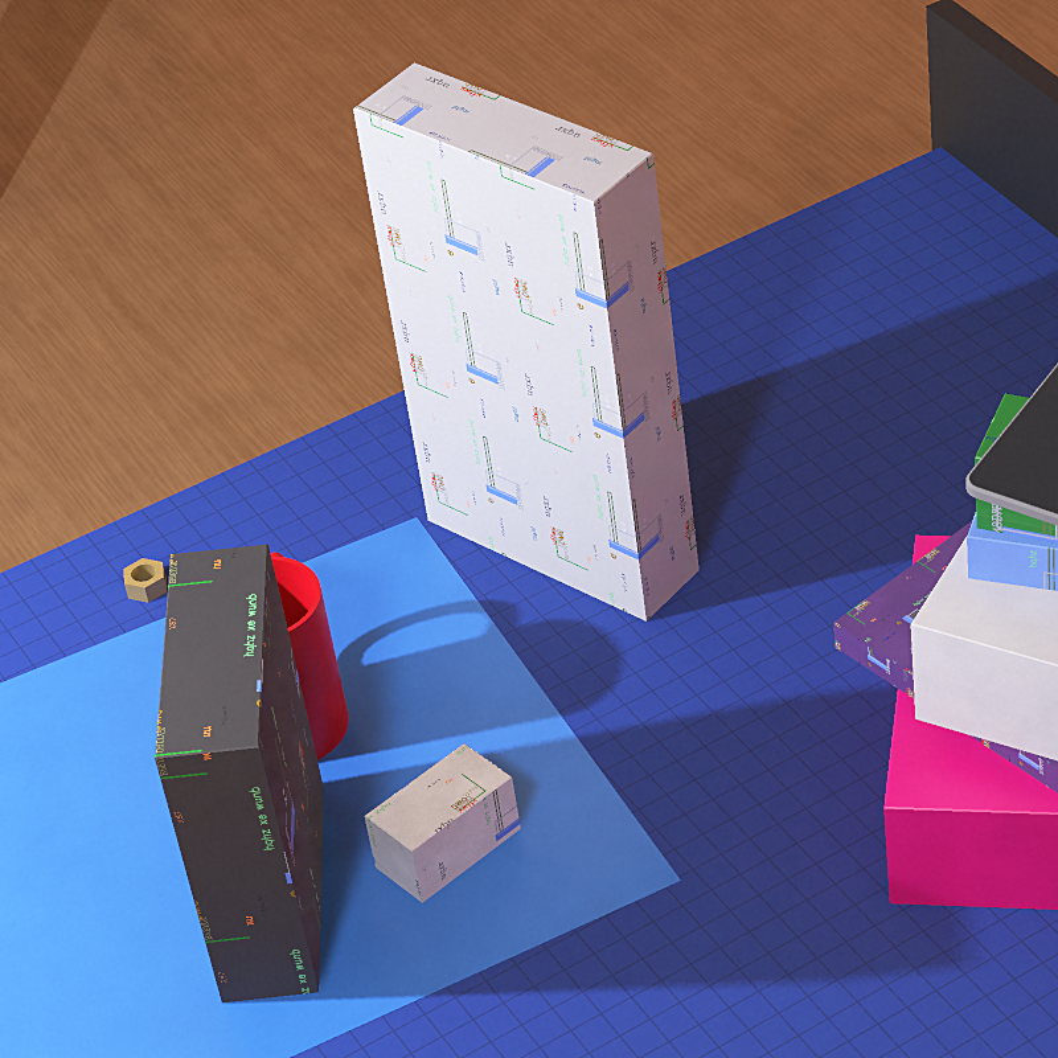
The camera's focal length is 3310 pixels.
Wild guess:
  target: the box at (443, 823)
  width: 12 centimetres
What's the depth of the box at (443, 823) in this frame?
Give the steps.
Actual size ≈ 6.1 cm
Edge pixels: (413, 781), (474, 862)
Size in pixels = √((474 - 413)² + (862 - 781)²) = 101 px
Distance = focal length · actual size / size in pixels = 3310 · 6.1 / 101 = 199.9 cm
